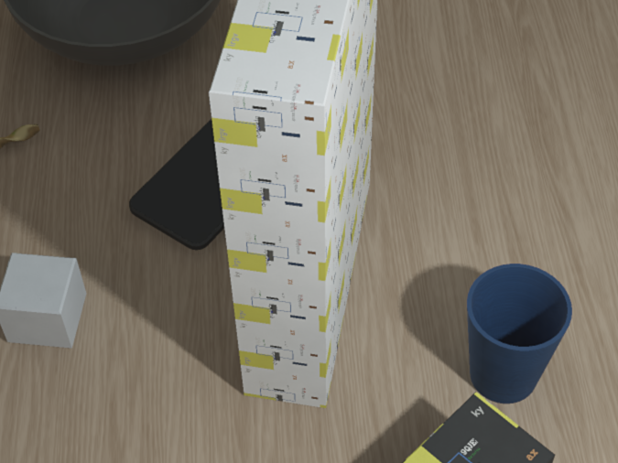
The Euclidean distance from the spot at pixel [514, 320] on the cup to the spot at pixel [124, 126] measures 372 mm.
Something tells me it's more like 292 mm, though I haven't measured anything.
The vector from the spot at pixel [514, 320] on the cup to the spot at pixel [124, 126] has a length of 372 mm.
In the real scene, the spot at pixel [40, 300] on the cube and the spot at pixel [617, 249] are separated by 436 mm, point to point.
